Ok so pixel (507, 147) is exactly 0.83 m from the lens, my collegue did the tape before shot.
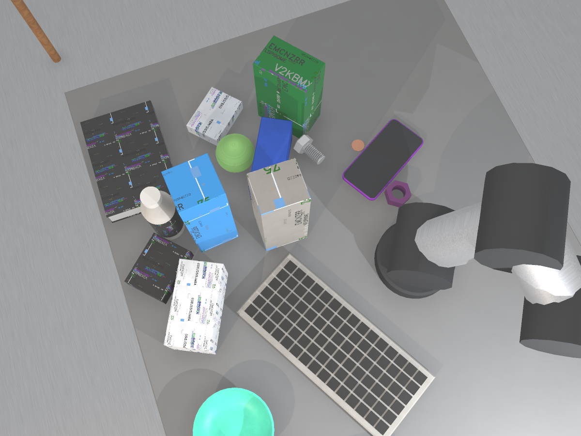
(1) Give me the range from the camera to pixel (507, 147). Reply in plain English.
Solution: The range from the camera to pixel (507, 147) is 0.83 m.
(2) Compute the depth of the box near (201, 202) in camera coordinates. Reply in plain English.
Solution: Along the camera's viewing axis, the box near (201, 202) is 0.621 m out.
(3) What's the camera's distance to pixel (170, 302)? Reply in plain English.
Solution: The camera depth at pixel (170, 302) is 0.76 m.
